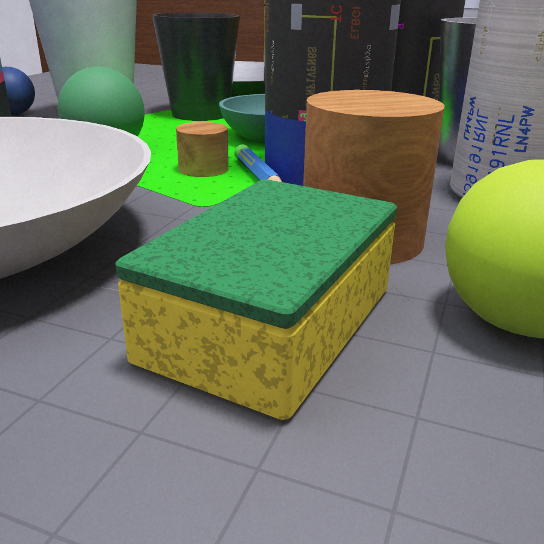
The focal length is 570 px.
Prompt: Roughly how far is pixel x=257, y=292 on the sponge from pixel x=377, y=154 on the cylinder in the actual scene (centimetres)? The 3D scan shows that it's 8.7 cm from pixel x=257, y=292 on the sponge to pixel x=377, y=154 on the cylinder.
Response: The distance from pixel x=257, y=292 on the sponge to pixel x=377, y=154 on the cylinder is 8.7 cm.

